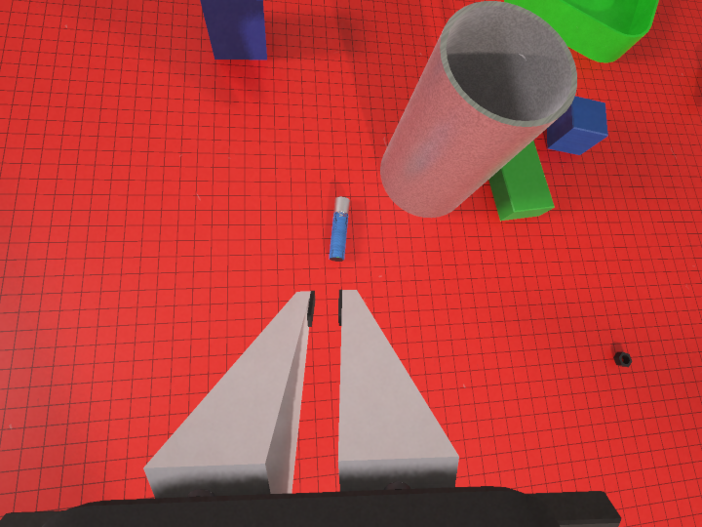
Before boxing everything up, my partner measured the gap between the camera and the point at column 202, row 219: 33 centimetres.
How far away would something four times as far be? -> 132 centimetres
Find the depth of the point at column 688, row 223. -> Approximately 42 centimetres
